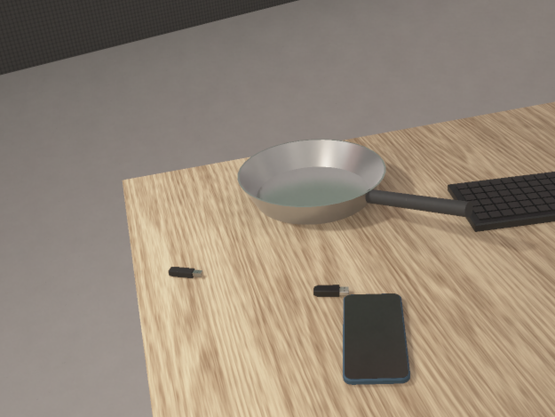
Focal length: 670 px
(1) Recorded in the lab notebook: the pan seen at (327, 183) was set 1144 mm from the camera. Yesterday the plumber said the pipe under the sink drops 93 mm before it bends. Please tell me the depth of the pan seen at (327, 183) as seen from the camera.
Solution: 1144 mm
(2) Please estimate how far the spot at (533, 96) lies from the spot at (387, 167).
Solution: about 2210 mm
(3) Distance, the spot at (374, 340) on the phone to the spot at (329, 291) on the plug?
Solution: about 110 mm
